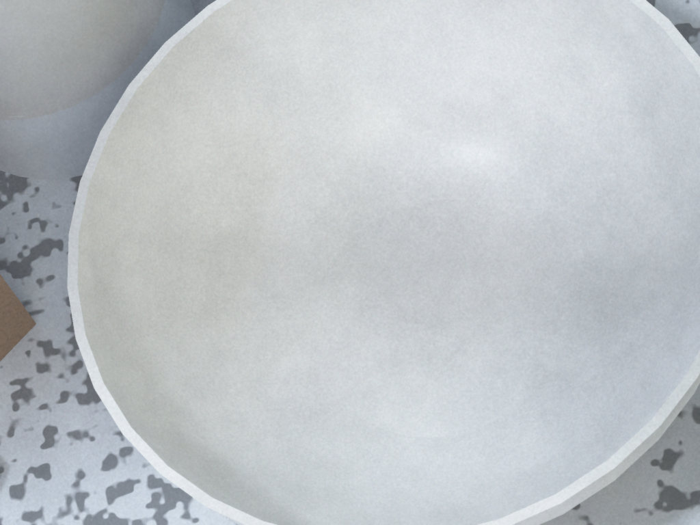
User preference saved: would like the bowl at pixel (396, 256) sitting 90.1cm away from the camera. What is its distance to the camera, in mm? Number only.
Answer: 849
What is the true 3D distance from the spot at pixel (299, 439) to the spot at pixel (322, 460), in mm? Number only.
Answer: 10
